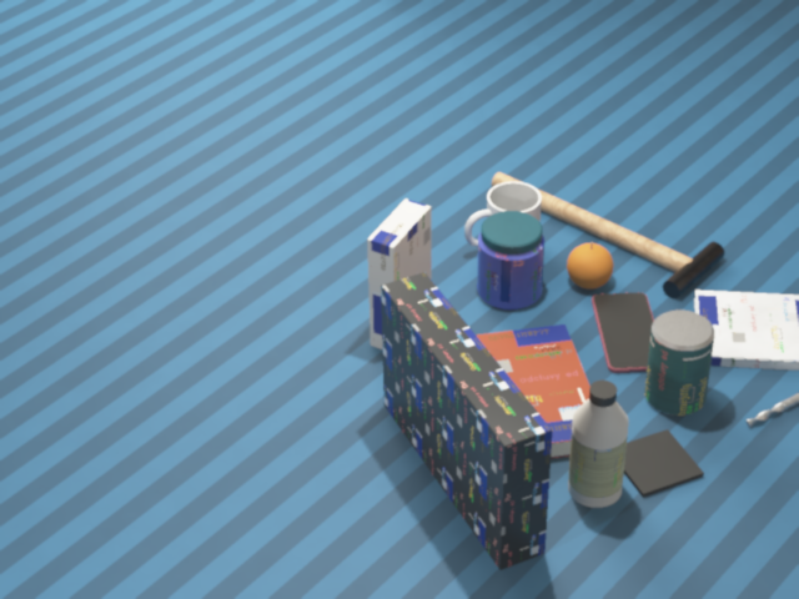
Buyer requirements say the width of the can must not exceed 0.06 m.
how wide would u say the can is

0.07 m.

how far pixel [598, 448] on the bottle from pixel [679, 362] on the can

0.18 m.

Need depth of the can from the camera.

1.95 m.

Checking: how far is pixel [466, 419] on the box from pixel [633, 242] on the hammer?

0.56 m.

